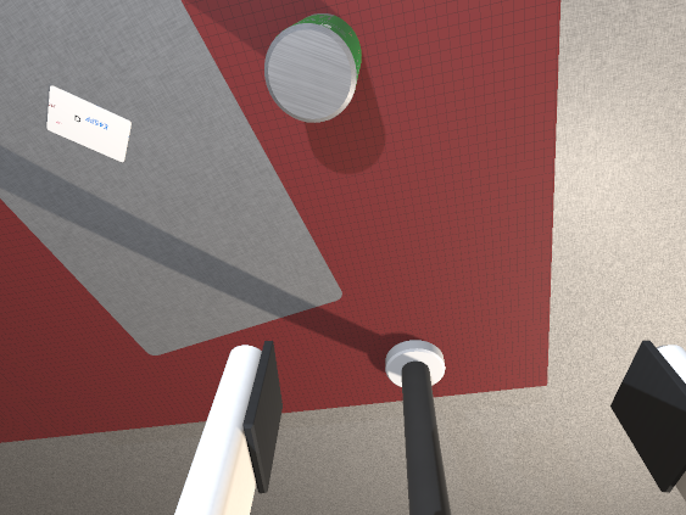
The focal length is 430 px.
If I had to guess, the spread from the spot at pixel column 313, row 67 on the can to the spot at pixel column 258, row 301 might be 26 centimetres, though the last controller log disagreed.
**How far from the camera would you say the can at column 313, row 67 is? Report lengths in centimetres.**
33.6

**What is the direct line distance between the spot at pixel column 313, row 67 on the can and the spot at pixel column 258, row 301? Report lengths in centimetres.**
36.4

